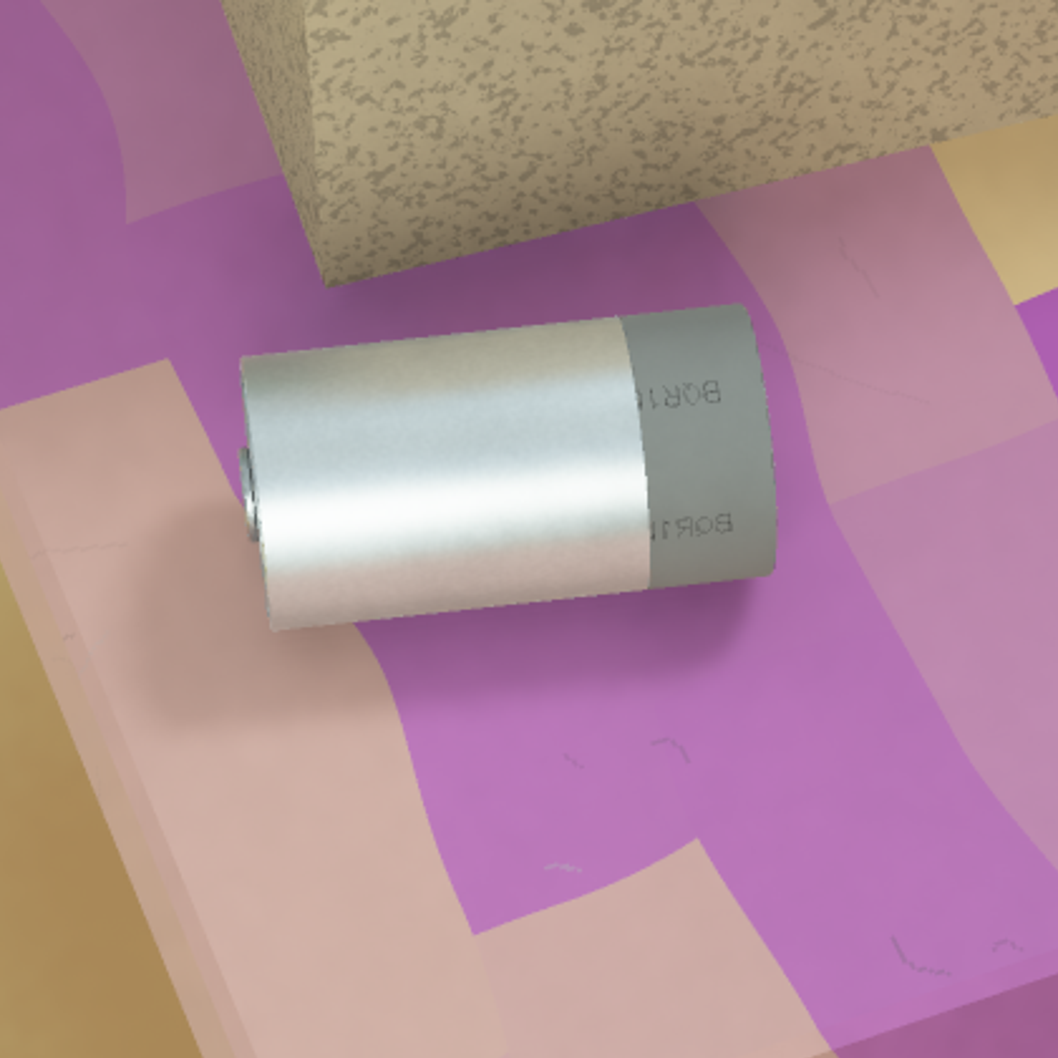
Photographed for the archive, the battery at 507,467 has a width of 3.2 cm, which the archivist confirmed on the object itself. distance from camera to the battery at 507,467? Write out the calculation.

Real size ≈ 3.2 cm (given)
Edge pixels: (492, 332), (522, 602)
Size in pixels = √((522 − 492)² + (602 − 332)²) = 272 px
Focal length ≈ 4890 px
Distance = focal length × real size / size in pixels = 4890 × 3.2 / 272 = 57.5 cm
